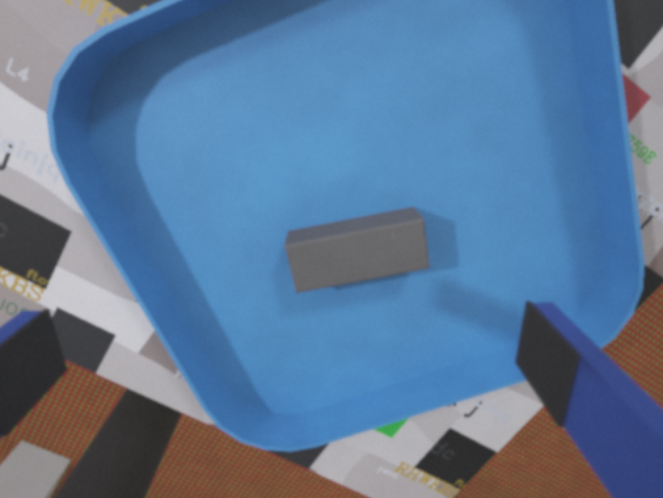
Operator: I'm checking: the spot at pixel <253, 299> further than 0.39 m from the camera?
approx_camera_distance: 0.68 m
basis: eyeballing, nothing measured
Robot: No
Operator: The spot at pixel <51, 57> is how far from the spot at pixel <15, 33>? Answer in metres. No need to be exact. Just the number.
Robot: 0.02
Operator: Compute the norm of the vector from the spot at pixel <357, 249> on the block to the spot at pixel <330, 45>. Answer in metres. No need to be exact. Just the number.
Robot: 0.1
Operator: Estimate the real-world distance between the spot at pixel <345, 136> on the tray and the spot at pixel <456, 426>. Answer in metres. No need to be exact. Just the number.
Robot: 0.21
